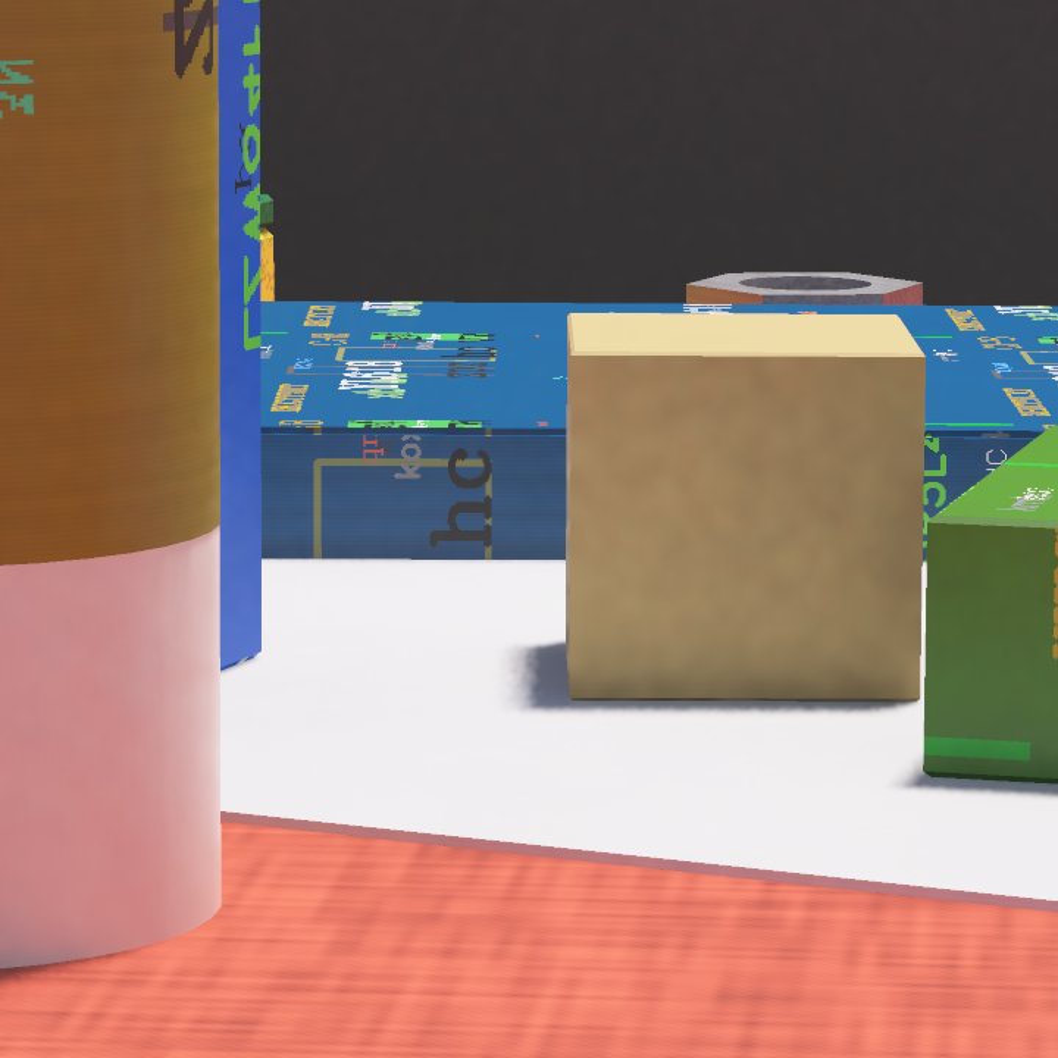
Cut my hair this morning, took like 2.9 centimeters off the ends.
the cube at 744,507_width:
4.4 centimeters.
